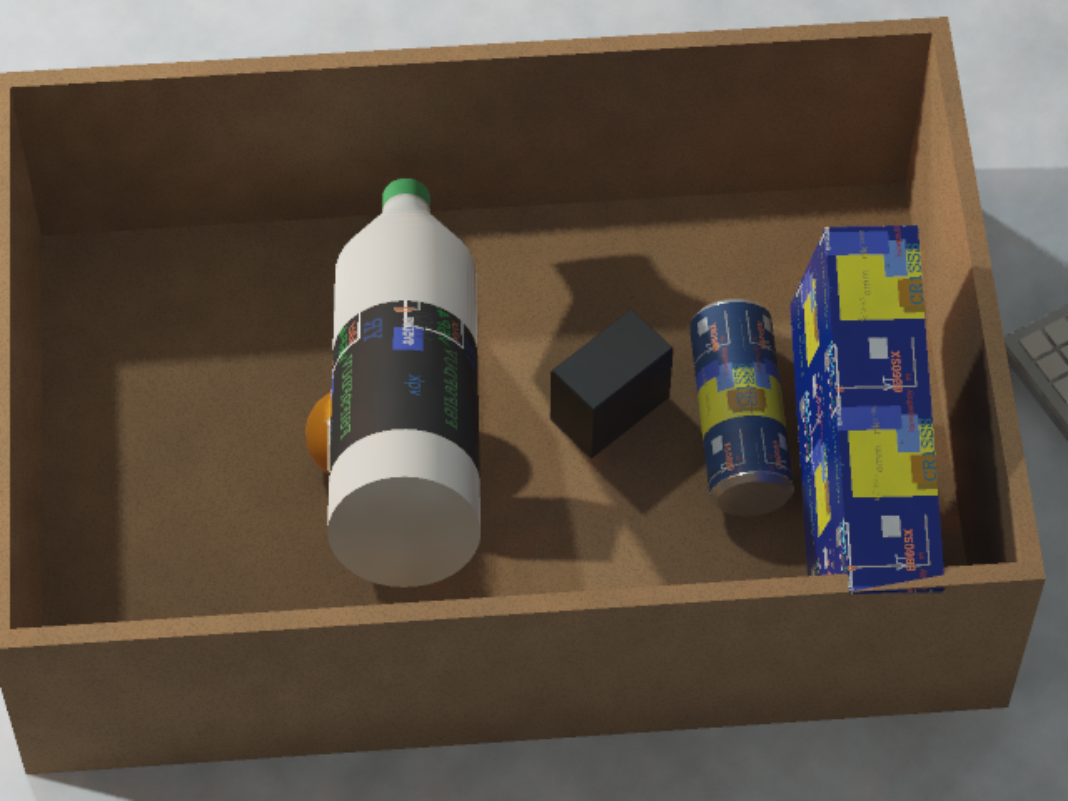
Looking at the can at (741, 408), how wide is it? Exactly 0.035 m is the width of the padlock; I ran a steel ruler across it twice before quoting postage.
0.05 m
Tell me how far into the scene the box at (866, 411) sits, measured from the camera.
1.98 m
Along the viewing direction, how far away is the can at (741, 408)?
2.15 m
